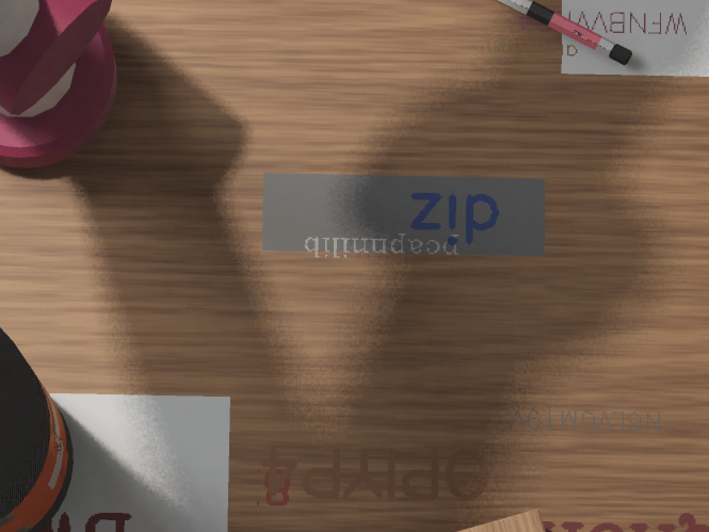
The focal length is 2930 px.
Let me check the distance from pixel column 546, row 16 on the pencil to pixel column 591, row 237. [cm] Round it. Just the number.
11
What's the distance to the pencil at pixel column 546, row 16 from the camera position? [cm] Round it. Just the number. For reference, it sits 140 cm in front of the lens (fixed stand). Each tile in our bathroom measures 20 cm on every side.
140
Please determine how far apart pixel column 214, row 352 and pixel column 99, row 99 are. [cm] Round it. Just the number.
13
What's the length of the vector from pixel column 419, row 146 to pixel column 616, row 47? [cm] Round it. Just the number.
10
